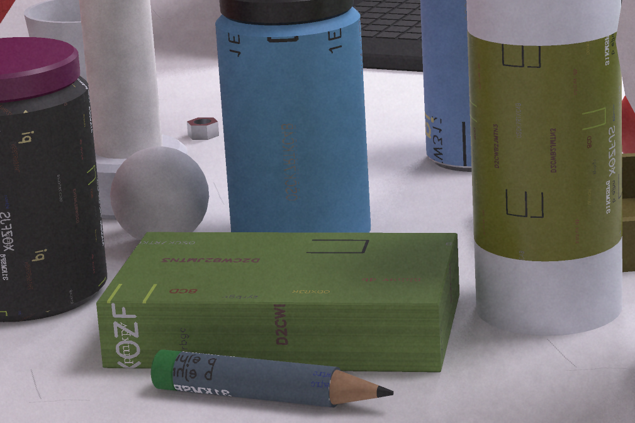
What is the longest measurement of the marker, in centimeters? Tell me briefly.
Somewhere around 11.8 centimetres.
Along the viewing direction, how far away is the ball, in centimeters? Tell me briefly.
Roughly 104.4 centimetres.
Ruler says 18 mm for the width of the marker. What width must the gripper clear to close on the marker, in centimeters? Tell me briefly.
From what you told me, 1.8 centimetres.
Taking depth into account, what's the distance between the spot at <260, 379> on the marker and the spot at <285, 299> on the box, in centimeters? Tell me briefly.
4.8 centimetres
